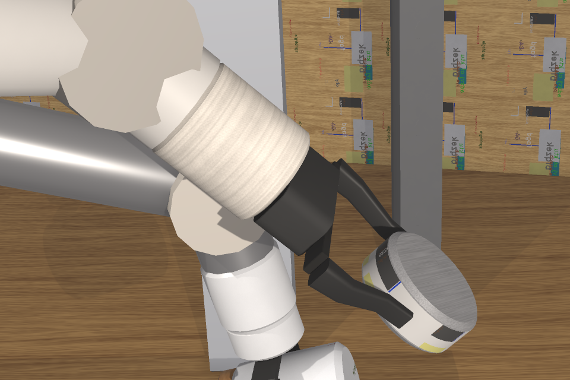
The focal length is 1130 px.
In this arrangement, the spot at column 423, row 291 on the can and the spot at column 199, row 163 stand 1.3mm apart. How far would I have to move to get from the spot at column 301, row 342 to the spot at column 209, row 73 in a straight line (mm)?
About 2055mm.

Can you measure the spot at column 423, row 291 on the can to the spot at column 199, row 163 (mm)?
I think there's been a mix-up: it looks like 172mm, not 1.3mm.

